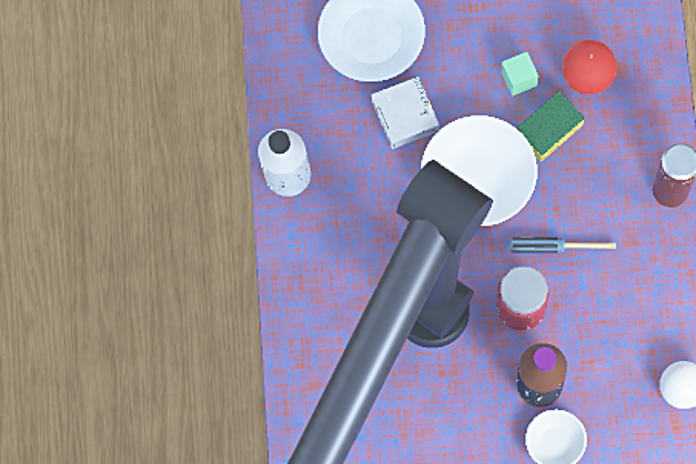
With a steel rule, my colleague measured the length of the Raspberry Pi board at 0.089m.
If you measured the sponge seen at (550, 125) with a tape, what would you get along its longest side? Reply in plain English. Around 0.08m, longest side.
